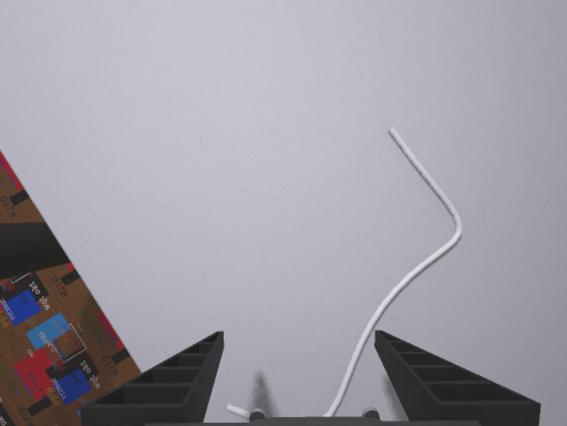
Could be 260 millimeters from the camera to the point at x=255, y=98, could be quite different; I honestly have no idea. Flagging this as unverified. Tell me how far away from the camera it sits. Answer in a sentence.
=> The point at x=255, y=98 is at a depth of 207 millimeters.
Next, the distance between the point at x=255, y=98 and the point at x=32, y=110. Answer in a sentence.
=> The vector from the point at x=255, y=98 to the point at x=32, y=110 has a length of 152 millimeters.
